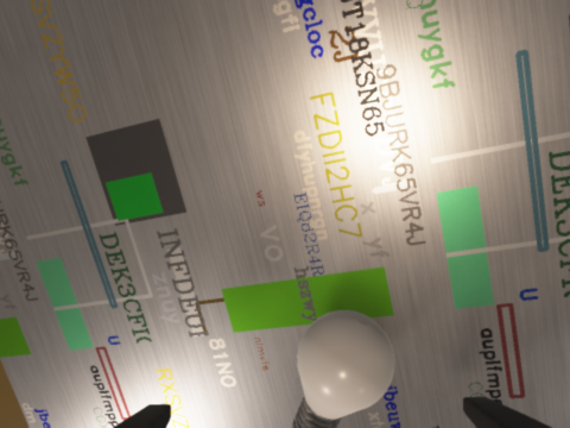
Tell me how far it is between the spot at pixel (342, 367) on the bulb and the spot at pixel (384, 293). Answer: 32mm
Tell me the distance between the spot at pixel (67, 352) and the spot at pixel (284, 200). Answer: 115mm
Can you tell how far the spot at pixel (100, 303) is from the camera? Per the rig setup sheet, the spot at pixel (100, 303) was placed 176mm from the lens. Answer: 176mm
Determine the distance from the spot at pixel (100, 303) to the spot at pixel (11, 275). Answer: 39mm
